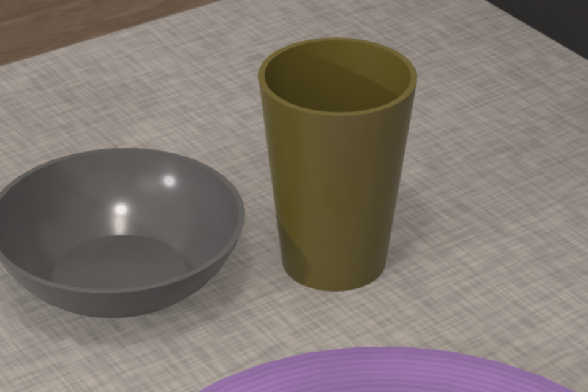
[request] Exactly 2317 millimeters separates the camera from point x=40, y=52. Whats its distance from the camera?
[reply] 2317 millimeters.
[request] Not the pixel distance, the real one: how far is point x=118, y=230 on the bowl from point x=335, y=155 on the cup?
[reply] 146 millimeters.
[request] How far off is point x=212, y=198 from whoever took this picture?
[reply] 860 millimeters.
